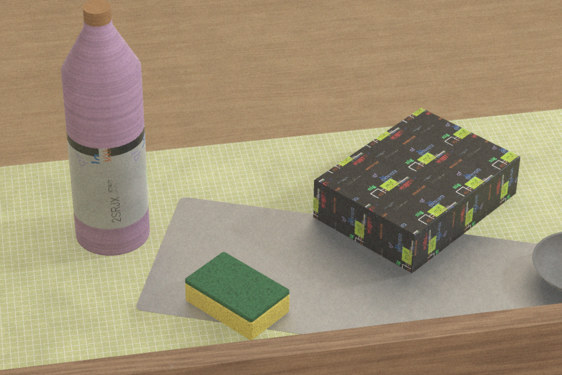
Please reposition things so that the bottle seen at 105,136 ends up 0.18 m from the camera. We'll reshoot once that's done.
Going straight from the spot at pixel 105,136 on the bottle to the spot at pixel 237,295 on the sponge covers 0.23 m.
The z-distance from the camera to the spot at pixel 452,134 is 1.93 m.
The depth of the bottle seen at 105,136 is 1.73 m.
